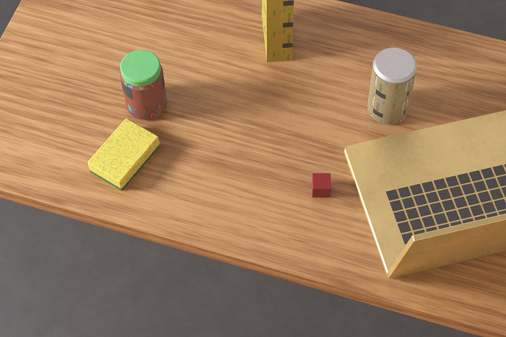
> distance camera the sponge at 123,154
1.71 metres.
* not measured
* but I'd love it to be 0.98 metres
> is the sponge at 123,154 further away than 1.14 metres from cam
Yes.
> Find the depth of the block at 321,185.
1.68 metres.
